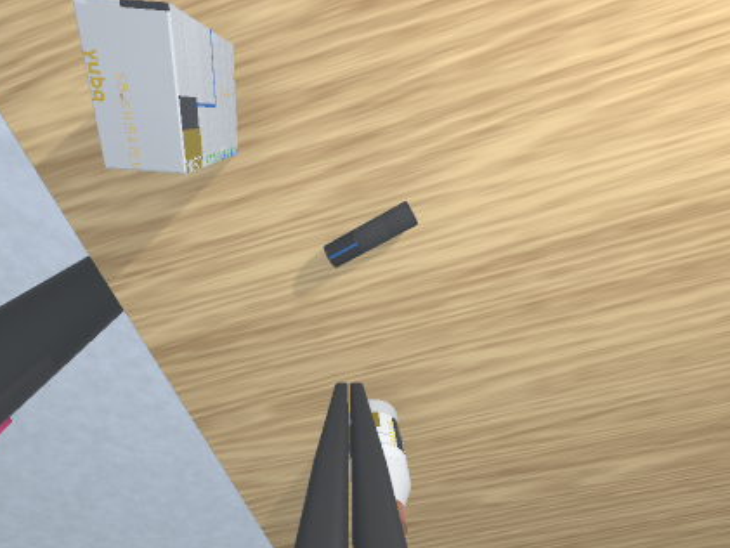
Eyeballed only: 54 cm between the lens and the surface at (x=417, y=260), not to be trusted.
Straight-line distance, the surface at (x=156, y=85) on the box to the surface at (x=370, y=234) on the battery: 14 cm.
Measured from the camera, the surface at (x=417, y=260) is 27 cm away.
